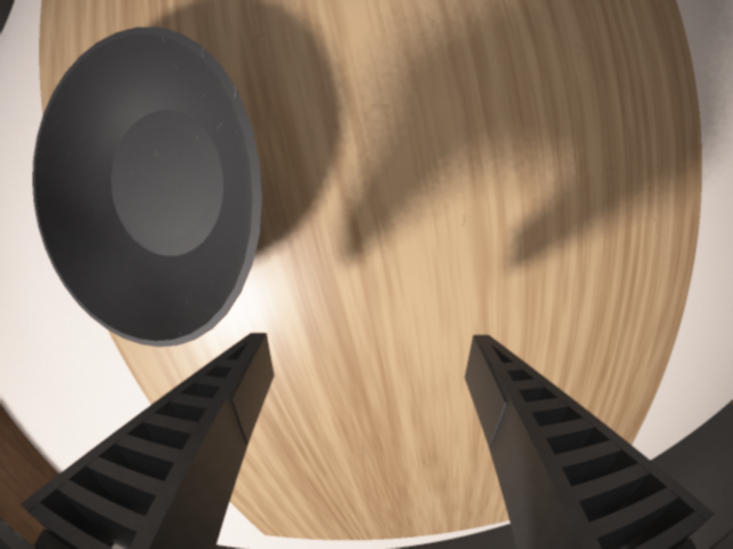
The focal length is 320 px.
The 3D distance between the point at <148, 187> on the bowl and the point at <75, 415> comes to 0.291 m.
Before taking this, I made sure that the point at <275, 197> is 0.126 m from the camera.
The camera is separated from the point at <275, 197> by 0.126 m.
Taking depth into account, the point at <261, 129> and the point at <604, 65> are 0.154 m apart.
